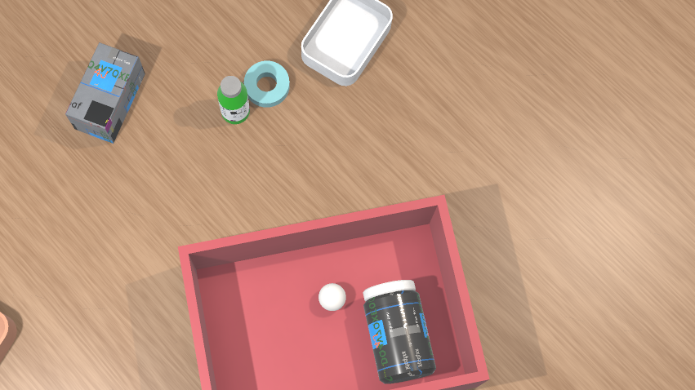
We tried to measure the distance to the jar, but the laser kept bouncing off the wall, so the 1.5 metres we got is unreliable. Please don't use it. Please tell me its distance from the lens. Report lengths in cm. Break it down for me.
True size: about 8.0 cm
Opposite edges: (370, 337), (426, 325)
Size in pixels = sqrt((426 - 370)^2 + (337 - 325)^2) = 57 px
Focal length: about 1140 px
Depth = focal length * true size / size in pixels = 1140 * 8.0 / 57 = 160.0 cm
